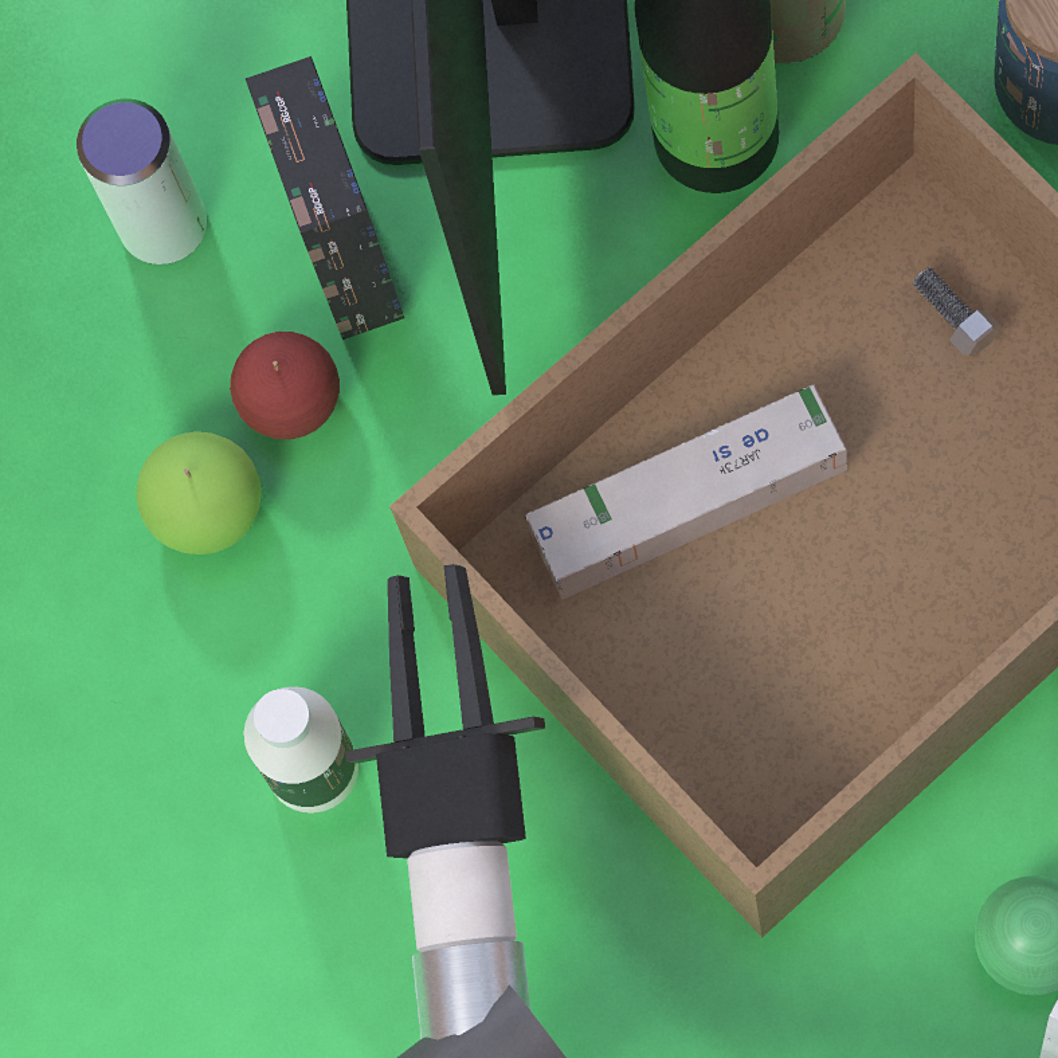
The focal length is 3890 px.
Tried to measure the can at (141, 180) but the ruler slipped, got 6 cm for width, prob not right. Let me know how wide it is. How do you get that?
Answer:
Distance ≈ 222.2 cm
Opposite edges: (100, 202), (183, 161)
Apparent size = √((183 - 100)² + (202 - 161)²) = 93 px
Physical size = distance · apparent size / focal length = 222.2 · 93 / 3890 = 5.3 cm
